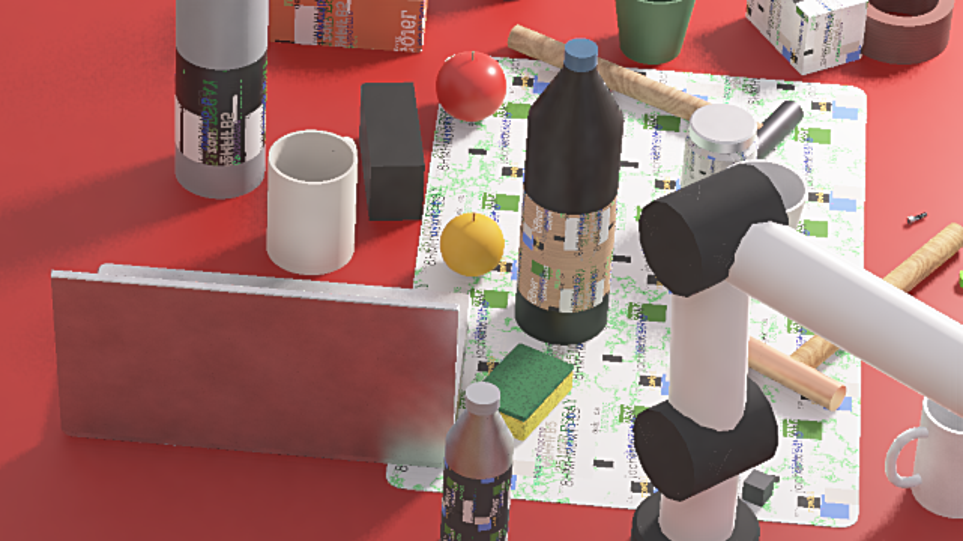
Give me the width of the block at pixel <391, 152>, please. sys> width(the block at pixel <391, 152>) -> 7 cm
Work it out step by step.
True span = 7.0 cm (given)
There's nothing to calculate: the width is 7.0 cm.
